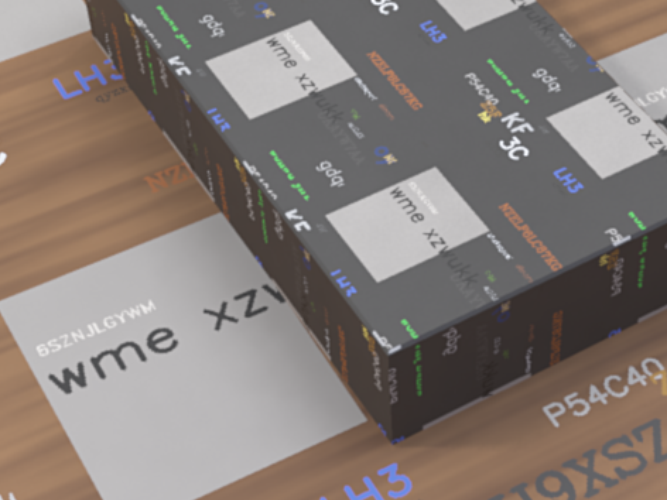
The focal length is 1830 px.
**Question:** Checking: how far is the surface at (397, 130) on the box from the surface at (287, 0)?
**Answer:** approximately 0.057 m

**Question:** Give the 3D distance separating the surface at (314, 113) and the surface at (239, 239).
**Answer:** approximately 0.043 m

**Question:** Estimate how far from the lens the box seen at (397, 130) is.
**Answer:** approximately 0.457 m

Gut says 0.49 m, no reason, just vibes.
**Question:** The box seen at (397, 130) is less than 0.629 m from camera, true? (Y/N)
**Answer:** Y

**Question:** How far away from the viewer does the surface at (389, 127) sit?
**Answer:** approximately 0.458 m

